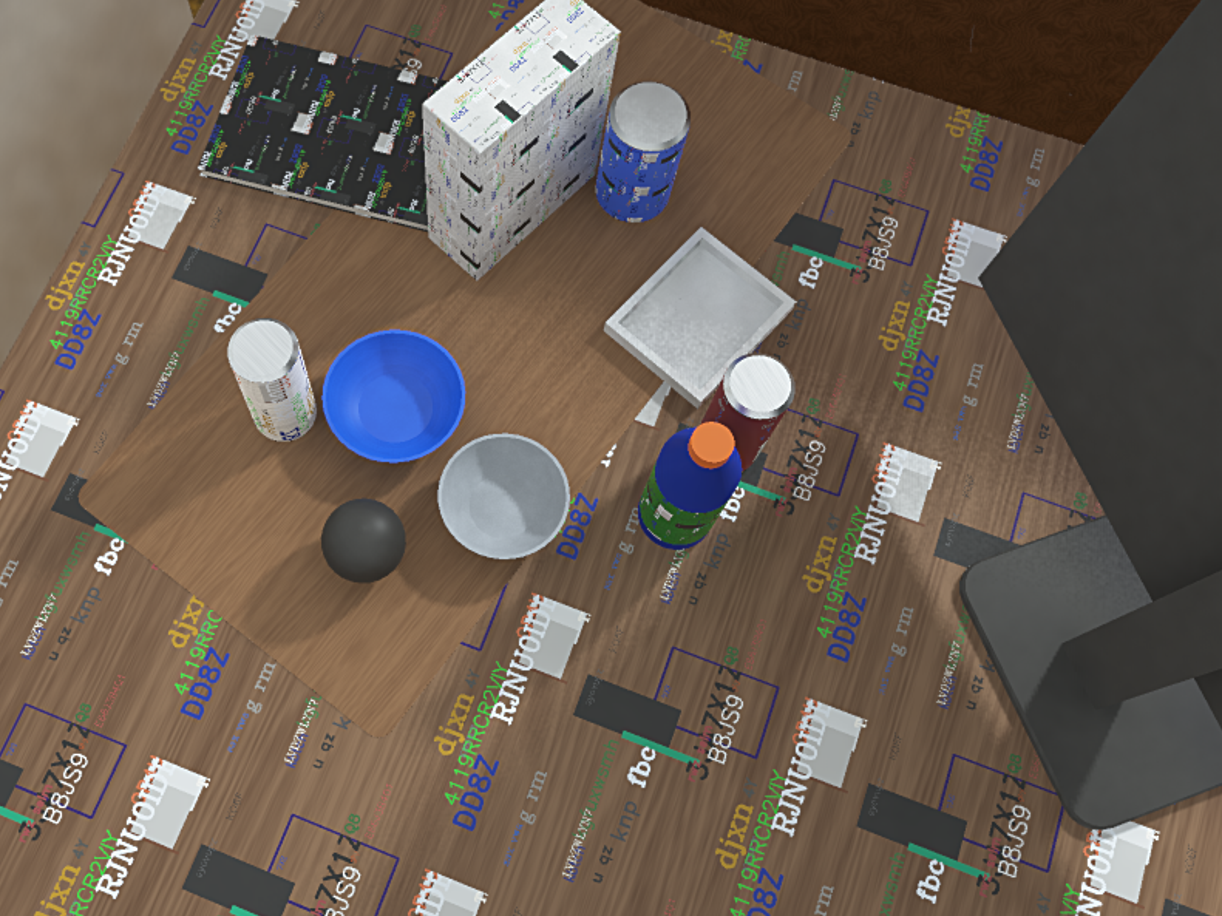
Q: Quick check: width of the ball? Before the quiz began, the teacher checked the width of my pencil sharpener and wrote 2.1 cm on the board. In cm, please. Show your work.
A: Distance from the camera ≈ 100.2 cm
Opposite edges: (322, 541), (405, 541)
Size in the image = 405 - 322 = 83 px
Focal length ≈ 1300 px
Physical size = distance from the camera · size in the image / focal length = 100.2 · 83 / 1300 = 6.4 cm
